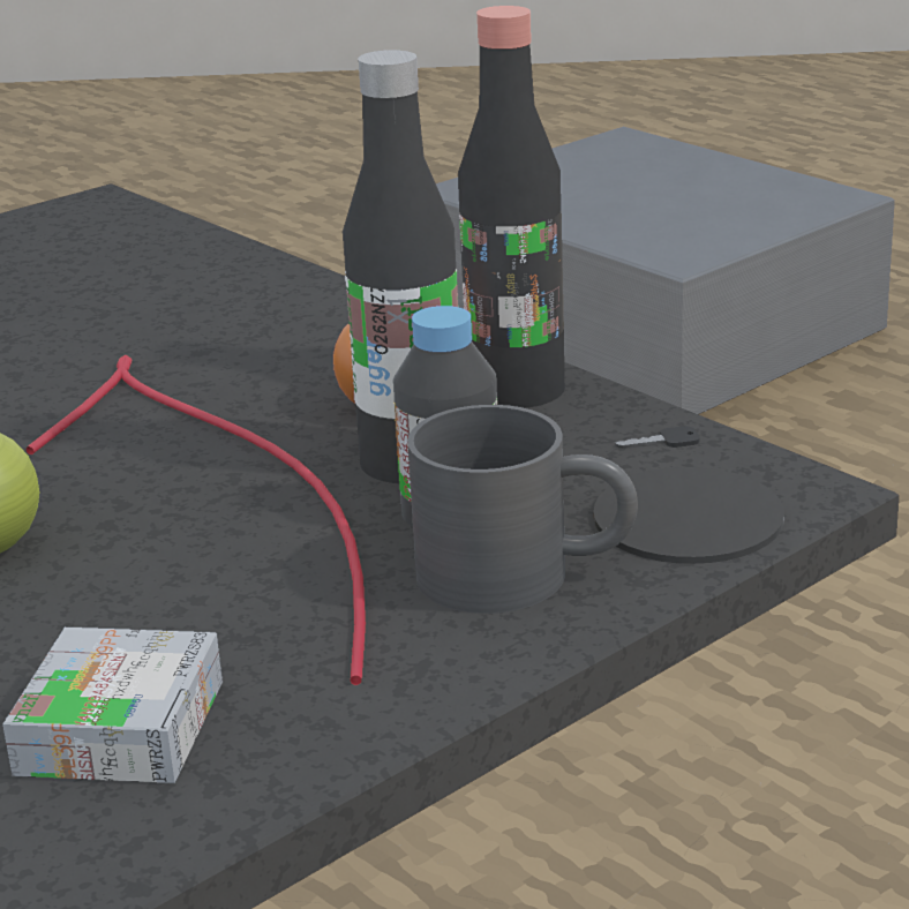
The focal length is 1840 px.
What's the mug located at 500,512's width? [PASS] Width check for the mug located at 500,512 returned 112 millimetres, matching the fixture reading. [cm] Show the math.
True size = 11.2 cm (given)
So the width is 11.2 cm.
